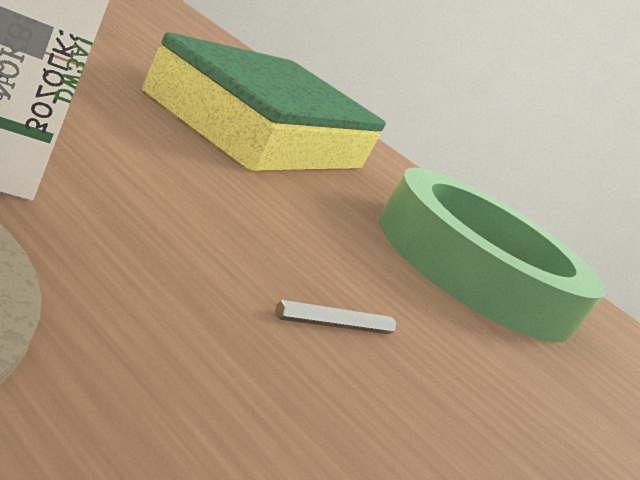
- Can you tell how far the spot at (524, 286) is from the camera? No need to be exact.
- 29cm.
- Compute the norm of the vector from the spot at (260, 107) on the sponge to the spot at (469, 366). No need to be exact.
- 13cm.
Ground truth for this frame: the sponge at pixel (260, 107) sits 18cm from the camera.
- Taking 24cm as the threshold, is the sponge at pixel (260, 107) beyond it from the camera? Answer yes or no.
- No.
